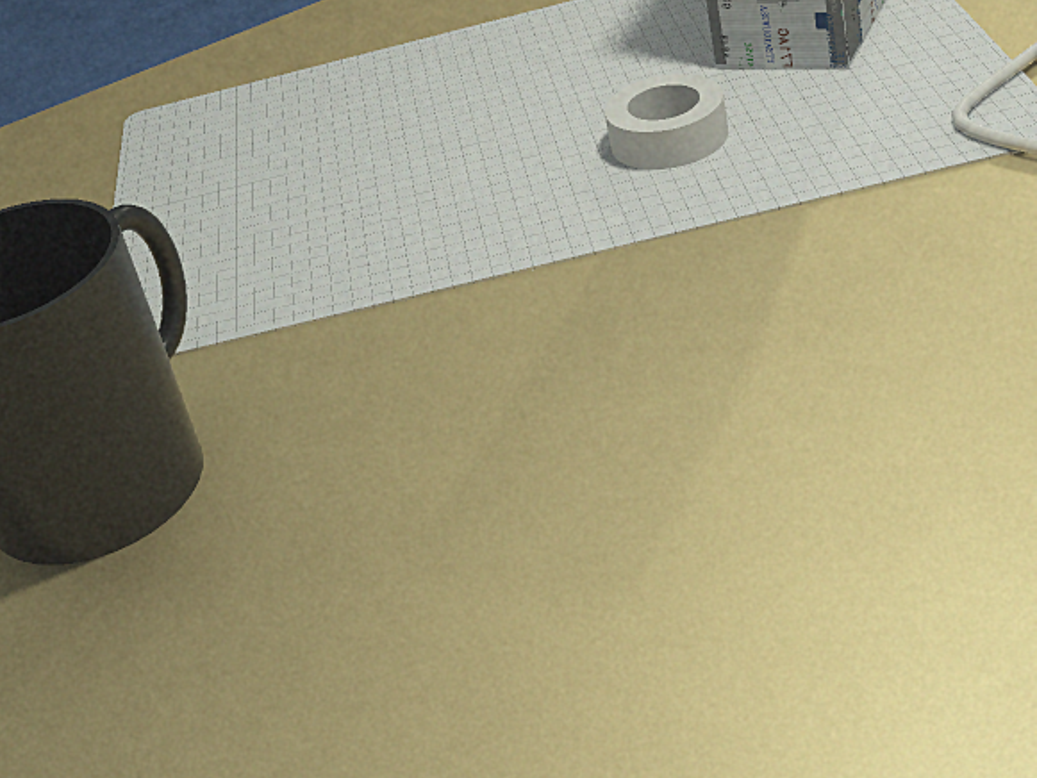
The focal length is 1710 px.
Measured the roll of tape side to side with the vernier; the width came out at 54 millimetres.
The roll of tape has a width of 54 millimetres.
